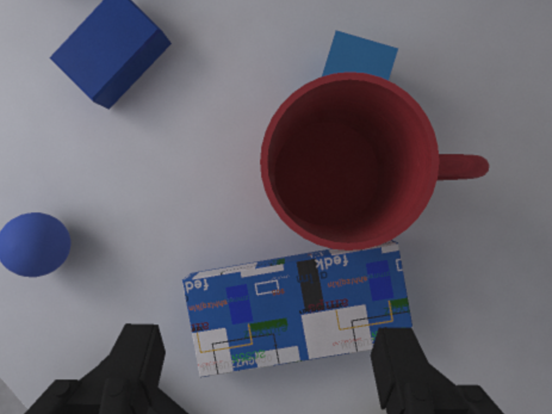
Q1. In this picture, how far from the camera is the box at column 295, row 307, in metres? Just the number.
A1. 0.24

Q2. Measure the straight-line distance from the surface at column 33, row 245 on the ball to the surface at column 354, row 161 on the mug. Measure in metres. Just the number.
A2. 0.197

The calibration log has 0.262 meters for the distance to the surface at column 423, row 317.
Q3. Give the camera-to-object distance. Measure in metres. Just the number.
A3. 0.262

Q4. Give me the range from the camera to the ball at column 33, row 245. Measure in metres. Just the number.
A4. 0.23

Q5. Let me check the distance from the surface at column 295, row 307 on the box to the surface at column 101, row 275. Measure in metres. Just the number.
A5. 0.131

